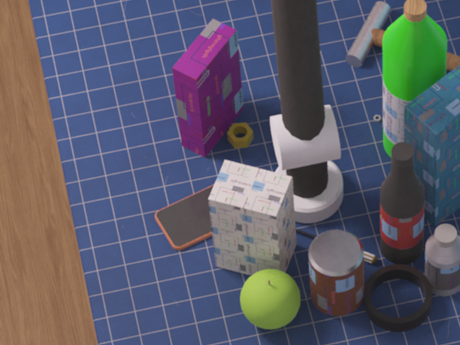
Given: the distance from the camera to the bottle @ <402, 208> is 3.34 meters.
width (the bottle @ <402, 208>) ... 0.06 meters
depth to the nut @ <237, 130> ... 3.6 meters
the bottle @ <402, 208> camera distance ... 3.34 meters
